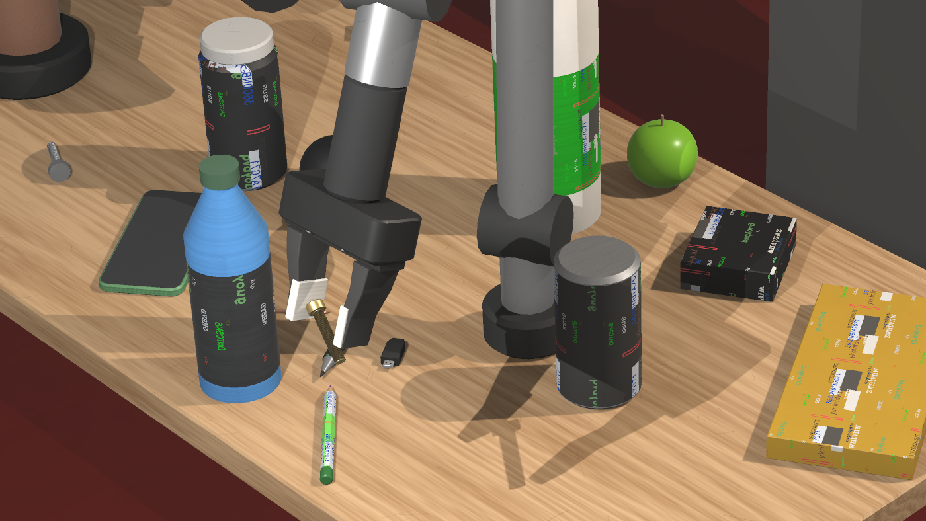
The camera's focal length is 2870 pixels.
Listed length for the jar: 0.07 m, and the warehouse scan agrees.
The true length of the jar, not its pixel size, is 0.07 m.
